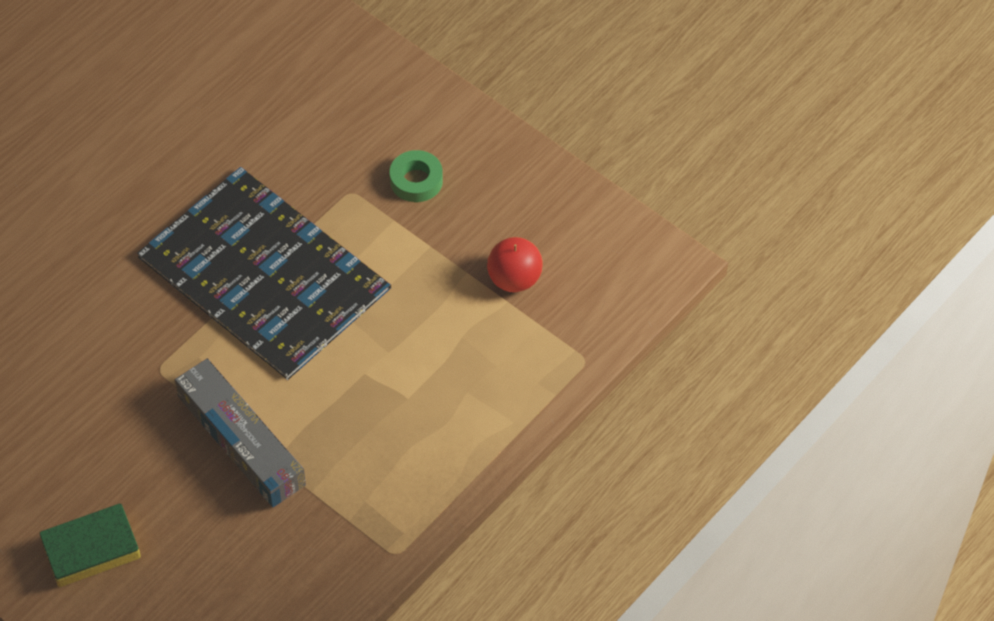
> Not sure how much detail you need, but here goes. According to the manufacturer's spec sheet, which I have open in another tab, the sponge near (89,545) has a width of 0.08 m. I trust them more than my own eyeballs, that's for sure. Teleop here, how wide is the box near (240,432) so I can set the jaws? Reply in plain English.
0.06 m
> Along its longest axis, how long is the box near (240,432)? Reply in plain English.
0.23 m.
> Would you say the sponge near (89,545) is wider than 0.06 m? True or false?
True
